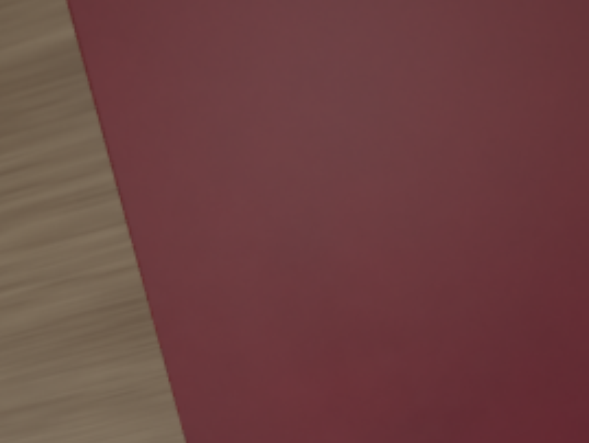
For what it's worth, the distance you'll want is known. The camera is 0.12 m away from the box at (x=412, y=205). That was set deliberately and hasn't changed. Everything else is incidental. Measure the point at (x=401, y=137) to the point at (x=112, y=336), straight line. The vector from the point at (x=401, y=137) to the point at (x=112, y=336) has a length of 0.12 m.
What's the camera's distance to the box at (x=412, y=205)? The depth of the box at (x=412, y=205) is 0.12 m.
